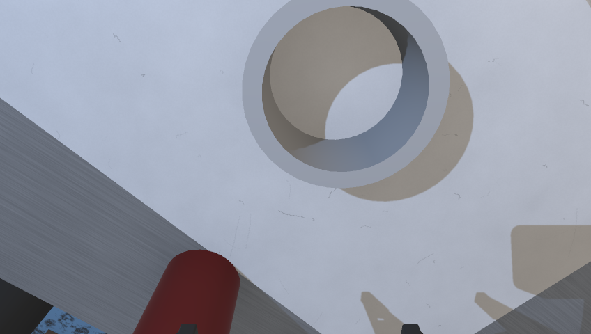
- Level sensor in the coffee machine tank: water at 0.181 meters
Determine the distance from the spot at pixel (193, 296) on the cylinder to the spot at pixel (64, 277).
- 0.122 meters
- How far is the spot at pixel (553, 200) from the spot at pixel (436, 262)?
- 0.086 meters
